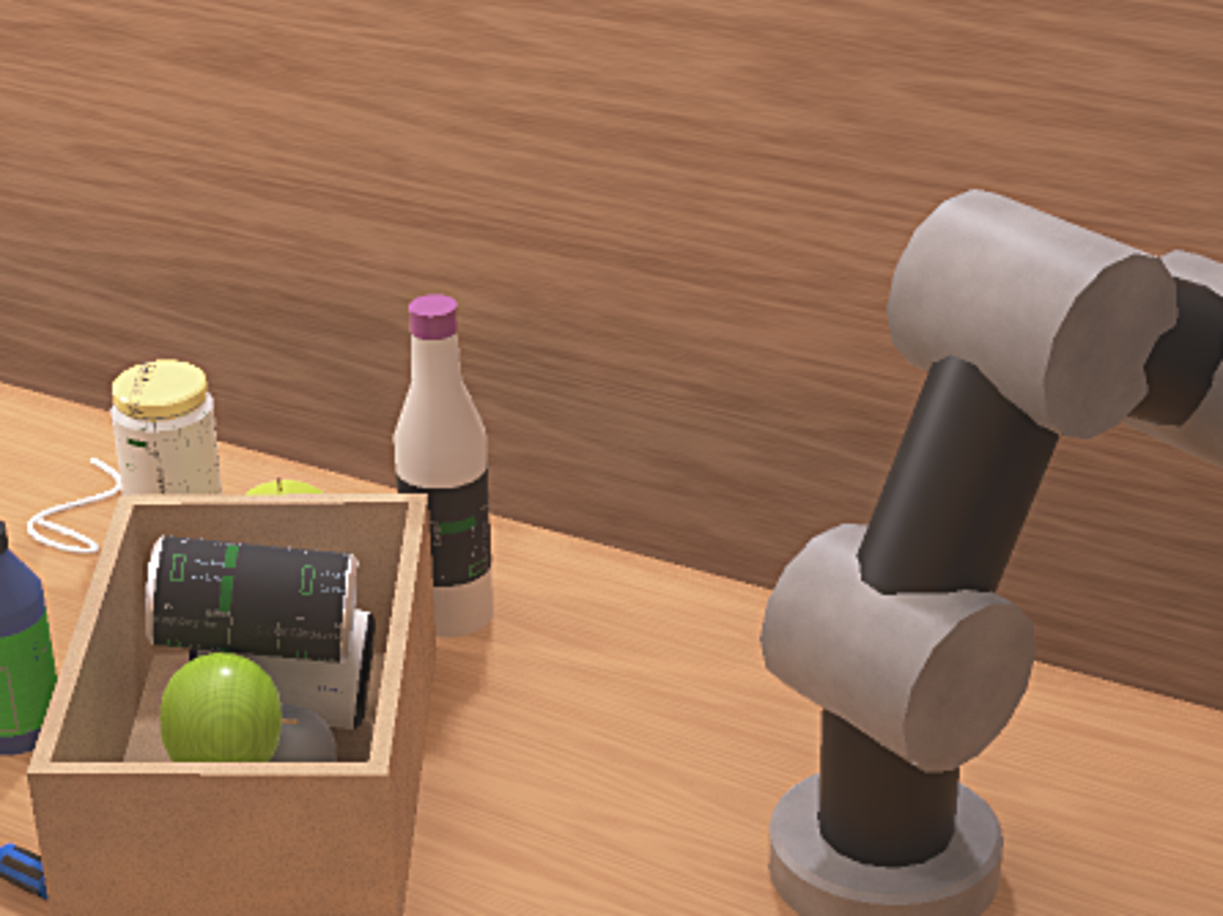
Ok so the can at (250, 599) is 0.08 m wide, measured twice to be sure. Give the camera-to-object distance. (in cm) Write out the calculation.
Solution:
Physical size ≈ 8.0 cm (given)
Endpoints: (246, 651), (255, 547)
Size in pixels = √((255 − 246)² + (651 − 547)²) = 104 px
Focal length ≈ 2570 px
Depth = focal length × physical size ÷ size in pixels = 2570 × 8.0 ÷ 104 = 197.7 cm
